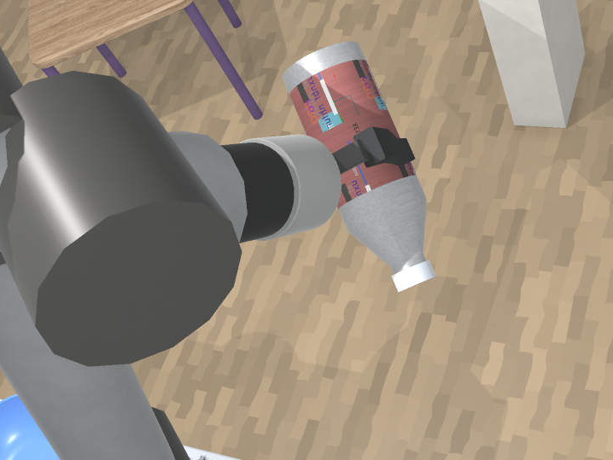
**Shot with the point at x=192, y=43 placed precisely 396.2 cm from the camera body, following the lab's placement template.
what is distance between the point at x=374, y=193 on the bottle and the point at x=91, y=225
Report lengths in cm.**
About 42.2 cm.

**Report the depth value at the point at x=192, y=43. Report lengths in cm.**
396.2 cm.

